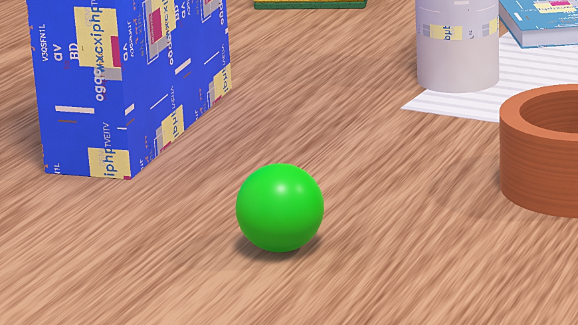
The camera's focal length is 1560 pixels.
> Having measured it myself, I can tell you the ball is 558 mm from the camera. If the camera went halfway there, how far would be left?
Going by the figure you gave, it's 279 mm.
